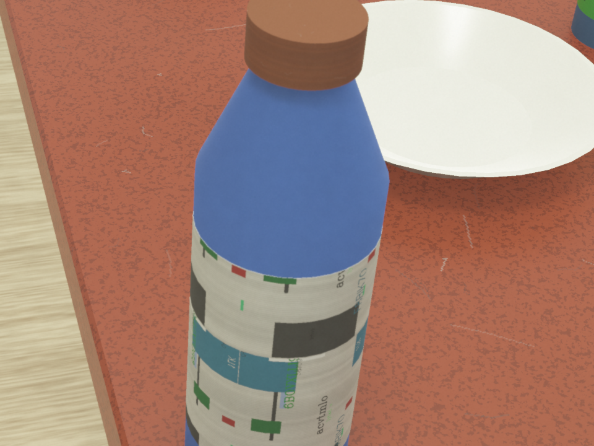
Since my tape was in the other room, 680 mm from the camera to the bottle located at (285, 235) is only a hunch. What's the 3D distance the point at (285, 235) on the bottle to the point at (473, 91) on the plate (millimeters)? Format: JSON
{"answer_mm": 283}
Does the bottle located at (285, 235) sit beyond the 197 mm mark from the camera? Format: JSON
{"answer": true}
